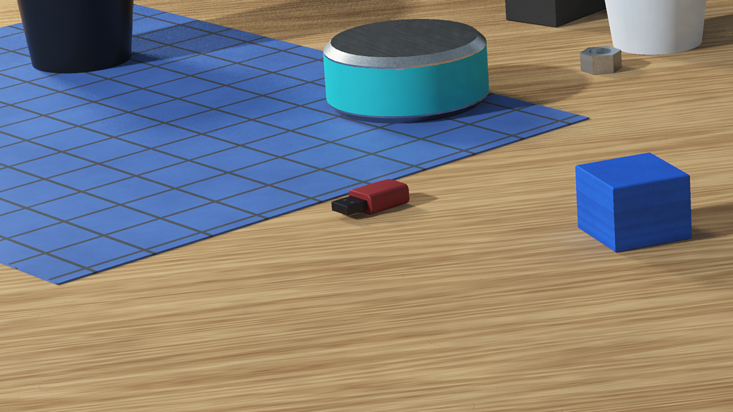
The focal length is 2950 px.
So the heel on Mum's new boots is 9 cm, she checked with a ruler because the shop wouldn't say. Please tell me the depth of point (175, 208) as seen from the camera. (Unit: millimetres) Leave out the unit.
1396
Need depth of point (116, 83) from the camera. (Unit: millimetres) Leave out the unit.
1618
